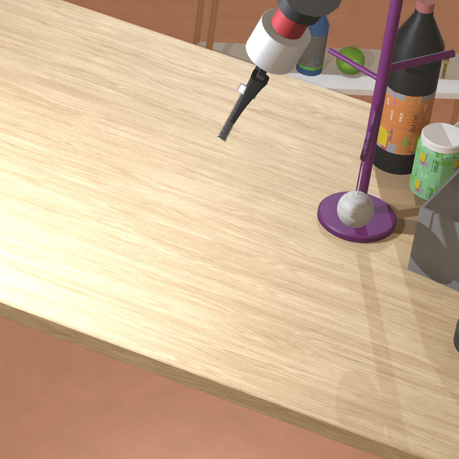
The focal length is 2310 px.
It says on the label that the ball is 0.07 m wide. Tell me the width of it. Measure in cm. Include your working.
Actual span = 7.0 cm (from the question)
No estimate is needed, so the answer is 7.0 cm.
